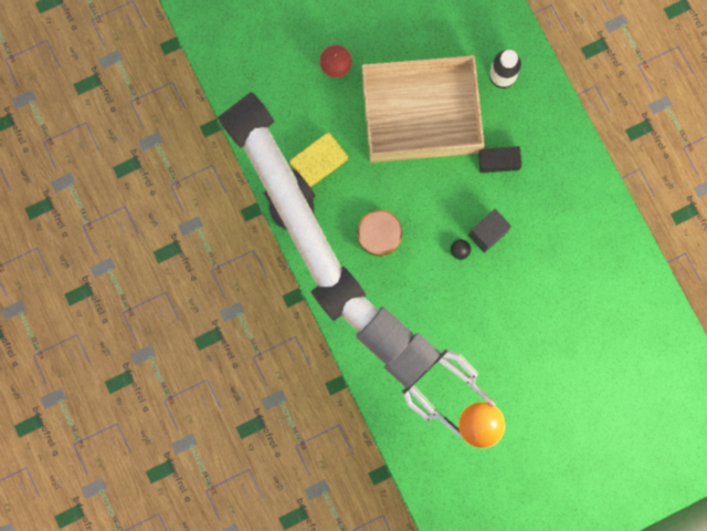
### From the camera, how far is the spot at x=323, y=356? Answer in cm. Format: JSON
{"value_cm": 310}

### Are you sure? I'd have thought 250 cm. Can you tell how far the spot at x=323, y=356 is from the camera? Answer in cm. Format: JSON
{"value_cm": 310}

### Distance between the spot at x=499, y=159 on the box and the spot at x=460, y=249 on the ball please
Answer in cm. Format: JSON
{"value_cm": 19}

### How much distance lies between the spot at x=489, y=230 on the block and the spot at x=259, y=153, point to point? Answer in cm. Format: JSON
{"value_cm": 50}

